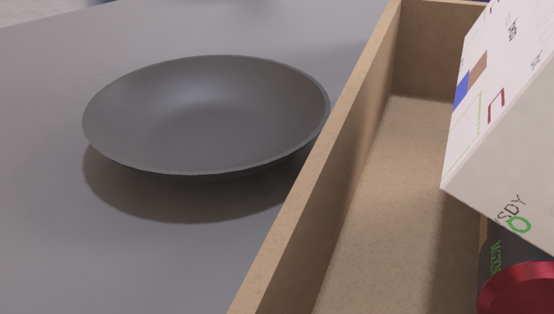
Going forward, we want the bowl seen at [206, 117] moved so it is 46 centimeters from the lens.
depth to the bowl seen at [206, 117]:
37.7 centimeters
